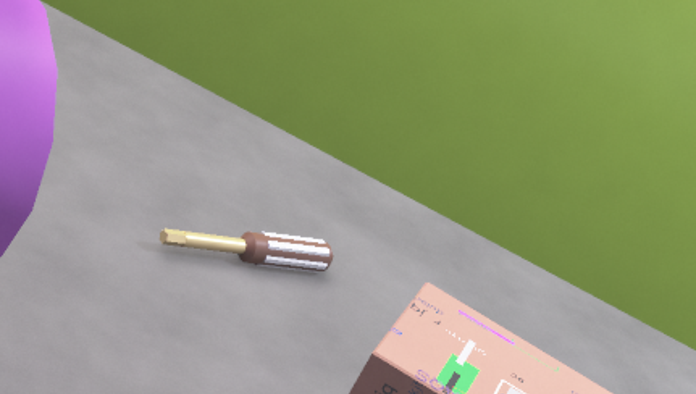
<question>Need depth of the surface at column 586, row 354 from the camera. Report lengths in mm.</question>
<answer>About 876 millimeters.</answer>
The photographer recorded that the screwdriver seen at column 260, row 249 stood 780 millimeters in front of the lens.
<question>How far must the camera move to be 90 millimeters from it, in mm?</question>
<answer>690 millimeters.</answer>
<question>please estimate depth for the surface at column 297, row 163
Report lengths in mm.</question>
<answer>About 907 millimeters.</answer>
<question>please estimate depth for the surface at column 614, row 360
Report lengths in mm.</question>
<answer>About 880 millimeters.</answer>
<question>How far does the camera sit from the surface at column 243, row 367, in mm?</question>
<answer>About 708 millimeters.</answer>
